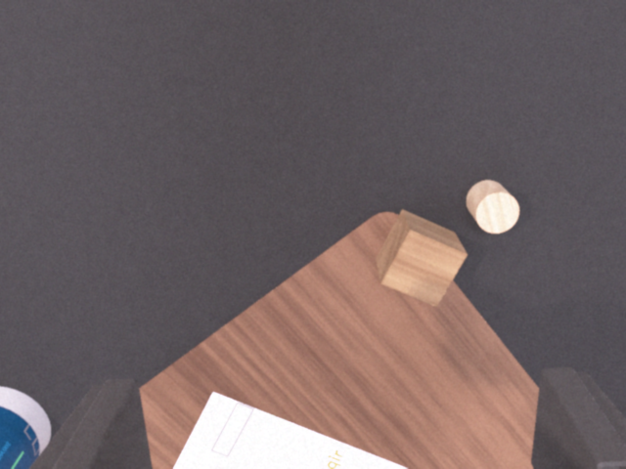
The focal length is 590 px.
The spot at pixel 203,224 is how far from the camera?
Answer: Roughly 12 in.
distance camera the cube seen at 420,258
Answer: Roughly 10.9 in.
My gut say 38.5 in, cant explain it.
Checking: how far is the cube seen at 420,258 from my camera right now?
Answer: Roughly 10.9 in.
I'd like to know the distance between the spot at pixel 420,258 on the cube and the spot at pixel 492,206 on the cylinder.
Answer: Roughly 1.7 in.
